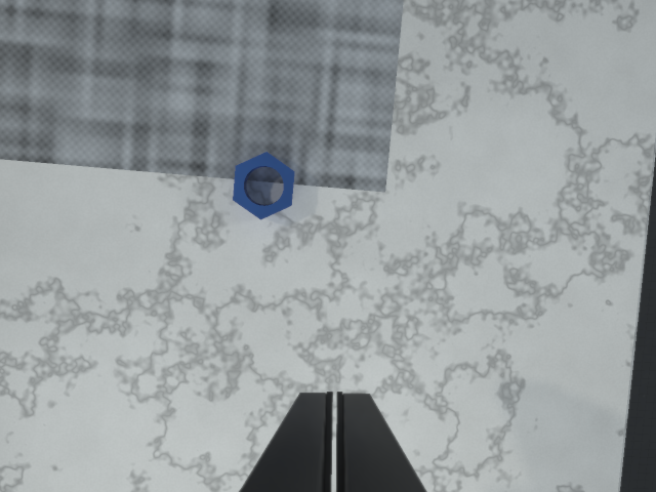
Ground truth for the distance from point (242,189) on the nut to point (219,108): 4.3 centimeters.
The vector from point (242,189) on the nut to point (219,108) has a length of 4.3 centimeters.
